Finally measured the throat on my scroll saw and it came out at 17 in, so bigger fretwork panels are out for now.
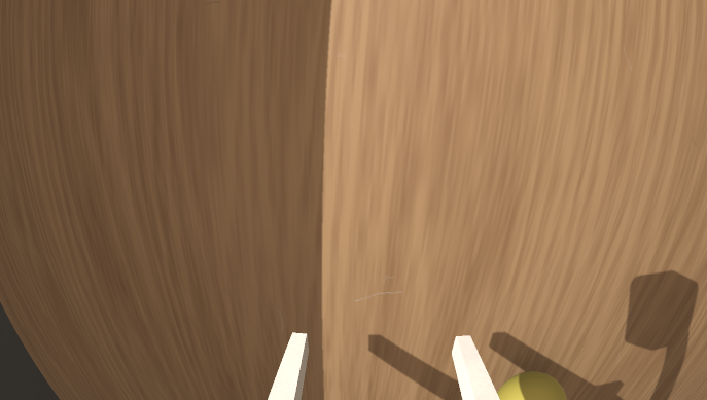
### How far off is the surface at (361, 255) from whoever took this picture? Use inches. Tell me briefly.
5.8 in from the camera.

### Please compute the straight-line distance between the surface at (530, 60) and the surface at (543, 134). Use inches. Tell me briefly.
Roughly 1.1 in.

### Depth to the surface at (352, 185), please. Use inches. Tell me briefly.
5.4 in from the camera.

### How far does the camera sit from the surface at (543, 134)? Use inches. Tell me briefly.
Looks like 4.8 in.

